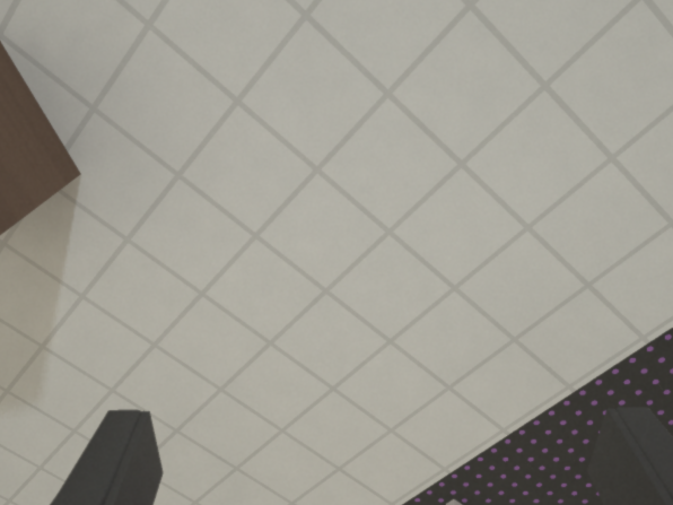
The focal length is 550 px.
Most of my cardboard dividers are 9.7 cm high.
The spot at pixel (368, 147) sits 17.4 cm from the camera.
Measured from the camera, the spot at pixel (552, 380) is 21.3 cm away.
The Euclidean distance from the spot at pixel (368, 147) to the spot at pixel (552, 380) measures 11.6 cm.
